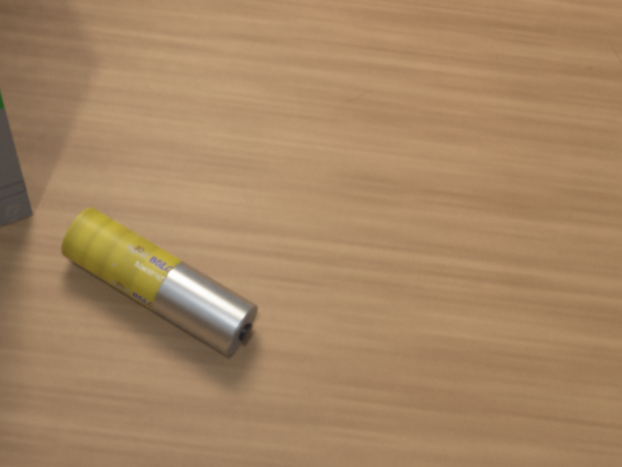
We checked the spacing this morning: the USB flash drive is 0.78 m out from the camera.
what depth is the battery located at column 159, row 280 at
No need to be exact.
~0.26 m
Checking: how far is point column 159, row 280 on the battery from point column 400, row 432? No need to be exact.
~0.07 m
